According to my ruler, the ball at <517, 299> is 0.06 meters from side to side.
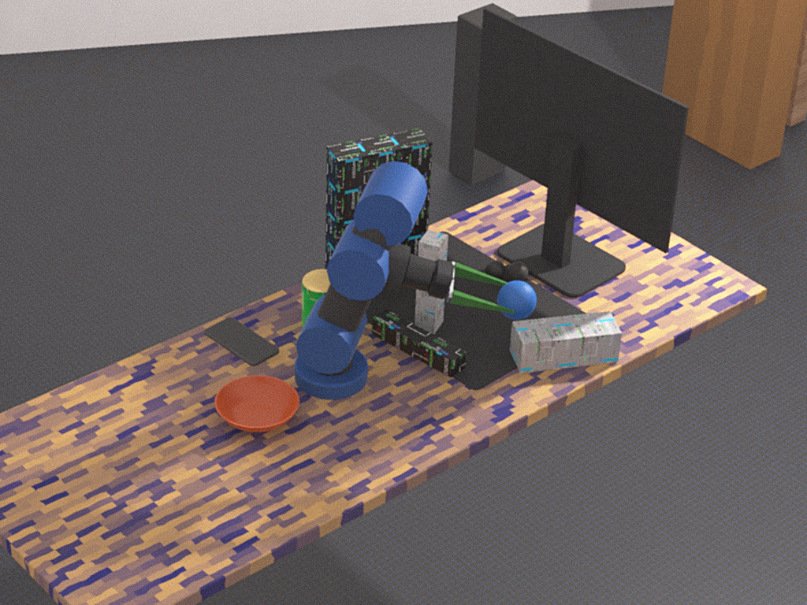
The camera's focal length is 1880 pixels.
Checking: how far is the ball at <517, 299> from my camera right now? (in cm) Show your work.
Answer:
True size = 6.0 cm (as stated)
Edge pixels: (502, 306), (534, 292)
Size in the image = √((534 - 502)² + (306 - 292)²) = 35 px
Distance from the camera = focal length · true size / size in the image = 1880 · 6.0 / 35 = 322.3 cm
